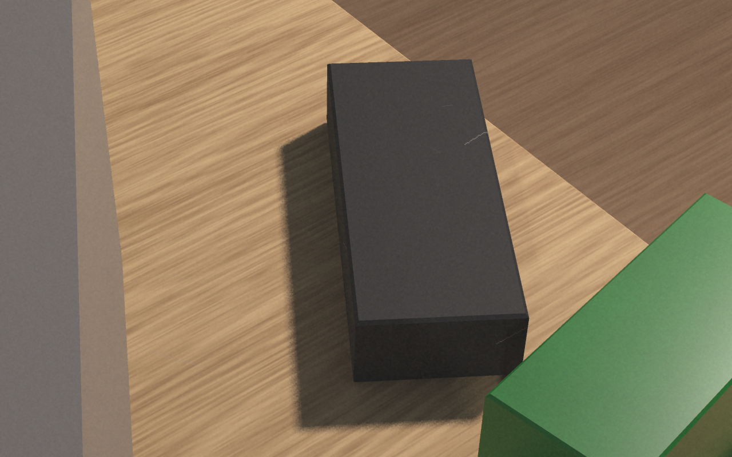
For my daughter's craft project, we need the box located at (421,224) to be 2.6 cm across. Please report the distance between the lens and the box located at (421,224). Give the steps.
True span ≈ 3.9 cm
Edge pixels: (338, 227), (505, 210)
Apparent span = √((505 - 338)² + (227 - 210)²) = 168 px
Focal length ≈ 1500 px
Distance = focal length · true span / apparent span = 1500 · 3.9 / 168 = 34.8 cm
